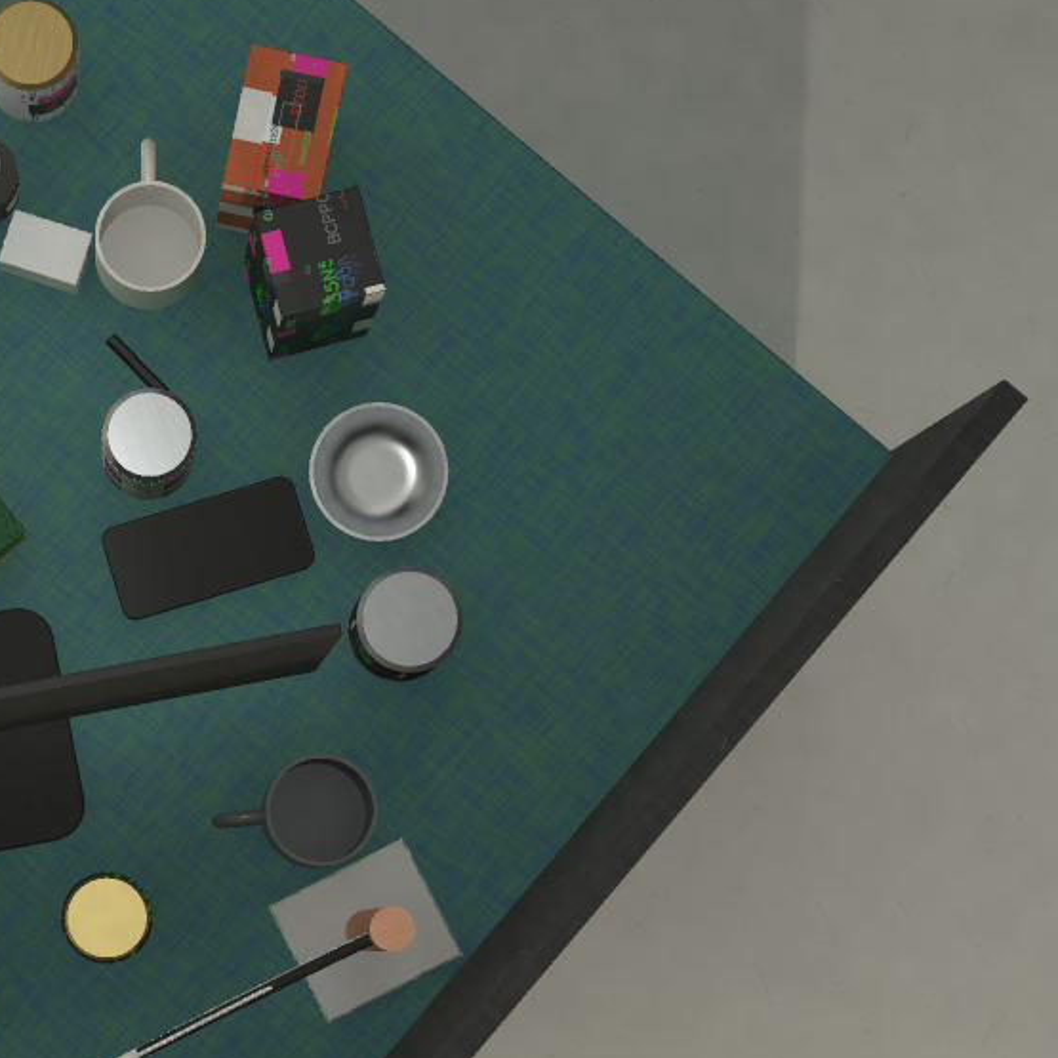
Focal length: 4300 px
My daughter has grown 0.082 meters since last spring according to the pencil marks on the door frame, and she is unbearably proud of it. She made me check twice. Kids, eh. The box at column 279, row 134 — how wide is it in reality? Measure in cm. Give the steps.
Distance from the camera ≈ 293.2 cm
Edges: (232, 134), (327, 155)
Size in pixels = √((327 − 232)² + (155 − 134)²) = 97 px
Real size = distance from the camera × size in pixels ÷ focal length = 293.2 × 97 ÷ 4300 = 6.6 cm
